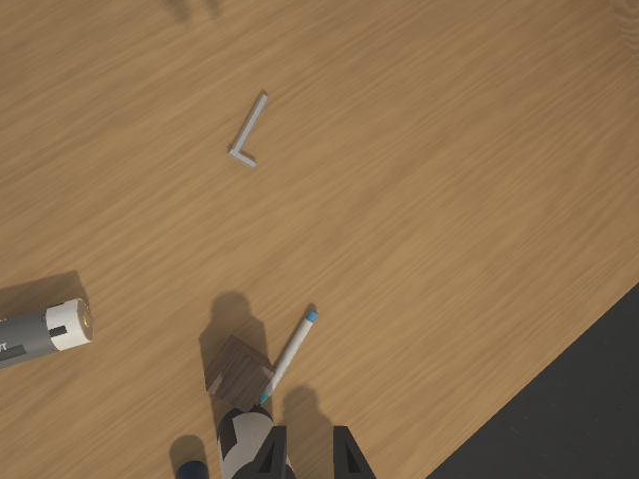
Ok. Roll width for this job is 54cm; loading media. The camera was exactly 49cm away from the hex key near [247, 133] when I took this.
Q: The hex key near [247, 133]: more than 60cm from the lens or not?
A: no
